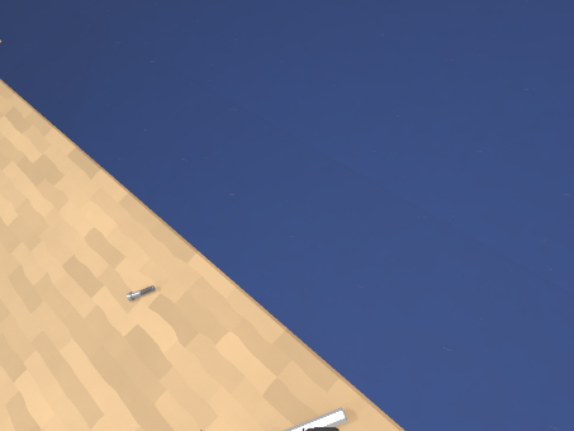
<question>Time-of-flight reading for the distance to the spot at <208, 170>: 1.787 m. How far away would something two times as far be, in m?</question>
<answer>3.574 m</answer>
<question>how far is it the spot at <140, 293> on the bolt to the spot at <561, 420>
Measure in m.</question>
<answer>About 1.242 m</answer>
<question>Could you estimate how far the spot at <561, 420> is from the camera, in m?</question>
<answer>About 1.081 m</answer>
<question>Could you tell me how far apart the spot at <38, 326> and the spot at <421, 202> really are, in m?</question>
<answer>About 1.346 m</answer>
